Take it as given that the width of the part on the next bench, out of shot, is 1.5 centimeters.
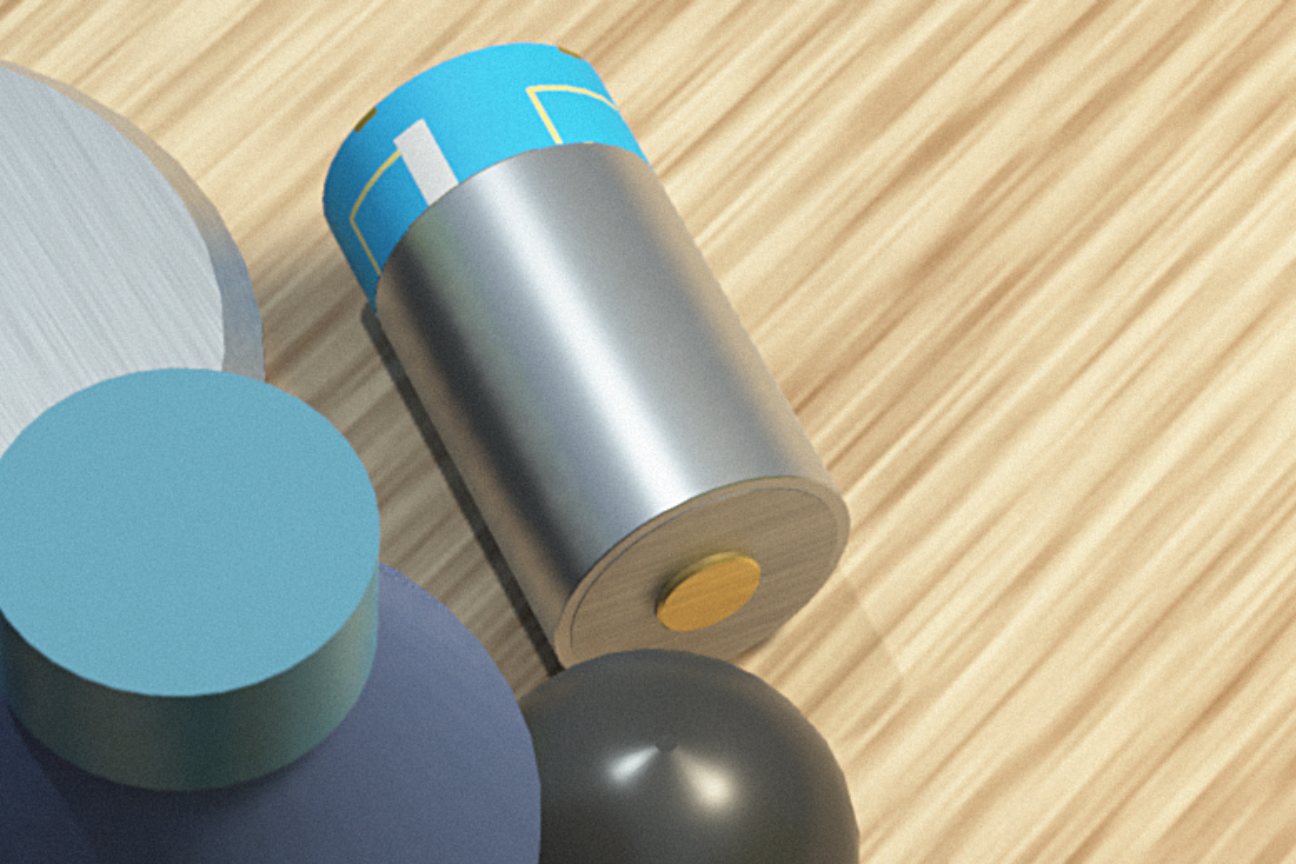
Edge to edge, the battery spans 3.3 centimeters.
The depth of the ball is 46.9 centimeters.
